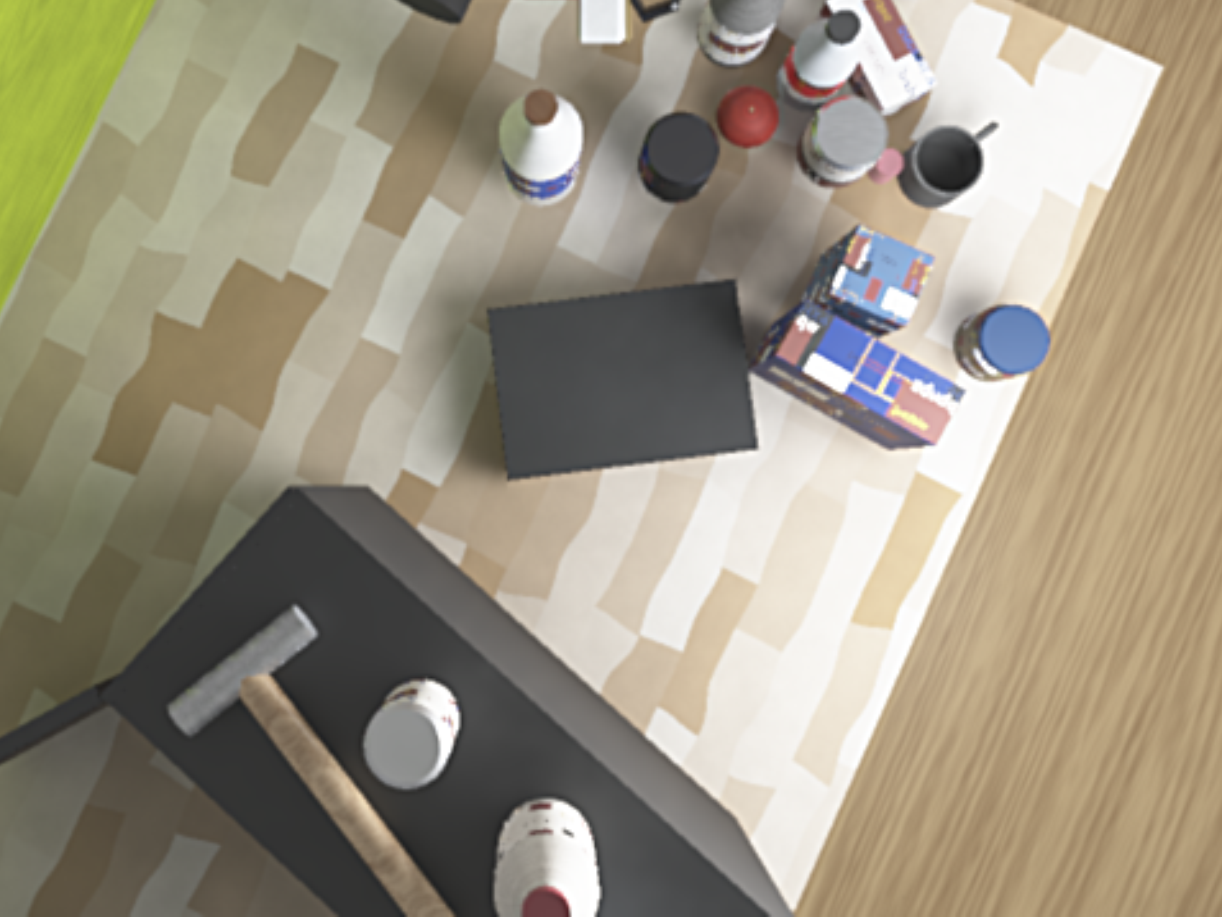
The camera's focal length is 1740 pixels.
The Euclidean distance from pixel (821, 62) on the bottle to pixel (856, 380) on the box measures 0.31 m.
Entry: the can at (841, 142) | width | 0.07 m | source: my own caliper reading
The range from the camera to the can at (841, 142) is 1.64 m.
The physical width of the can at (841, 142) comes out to 0.07 m.
